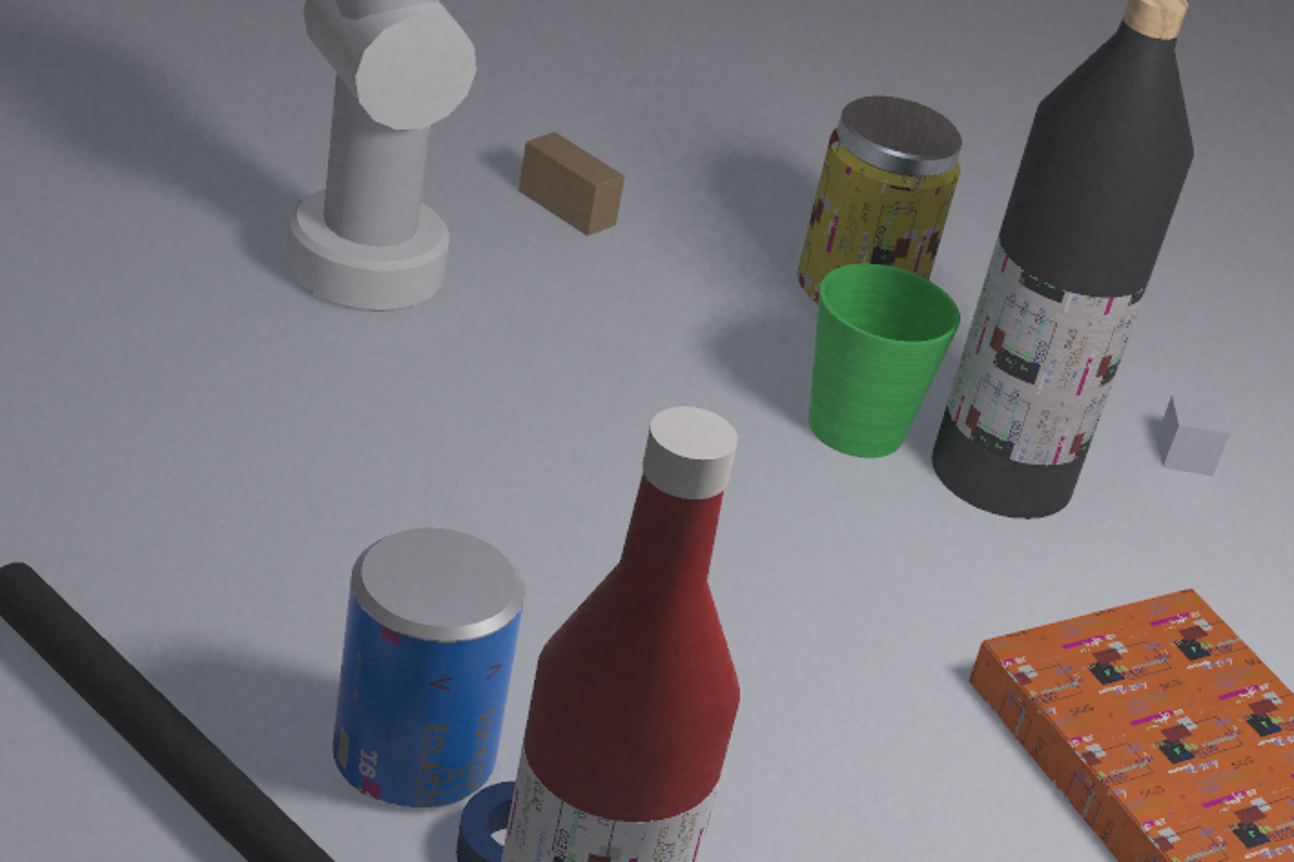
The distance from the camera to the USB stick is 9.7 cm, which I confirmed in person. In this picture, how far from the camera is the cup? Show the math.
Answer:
True size ≈ 7.0 cm
Endpoints: (815, 356), (937, 366)
Size in pixels = √((937 − 815)² + (366 − 356)²) = 122 px
Focal length ≈ 2170 px
Distance = focal length × true size / size in pixels = 2170 × 7.0 / 122 = 124.5 cm
